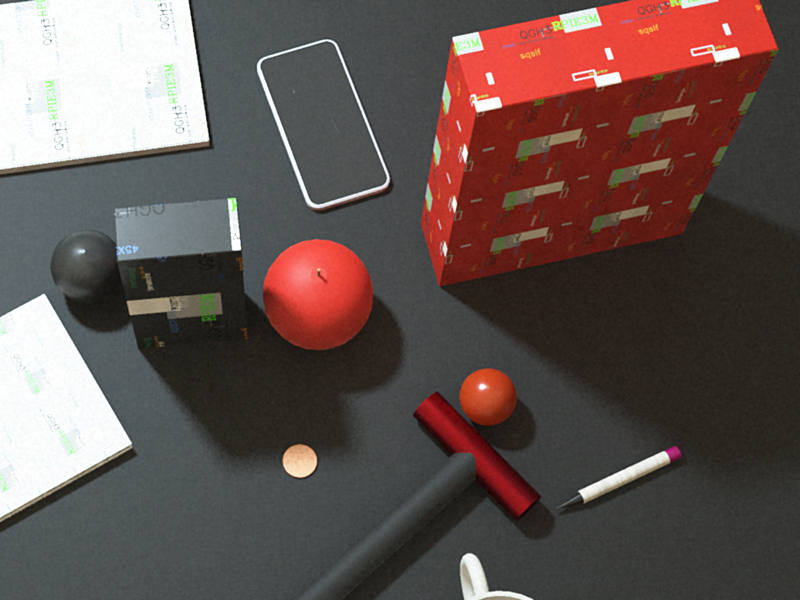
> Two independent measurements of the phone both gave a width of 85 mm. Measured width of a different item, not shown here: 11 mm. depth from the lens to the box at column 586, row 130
1346 mm
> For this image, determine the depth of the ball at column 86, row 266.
1533 mm
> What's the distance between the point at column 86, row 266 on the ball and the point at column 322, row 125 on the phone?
283 mm
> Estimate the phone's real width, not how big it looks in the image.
85 mm
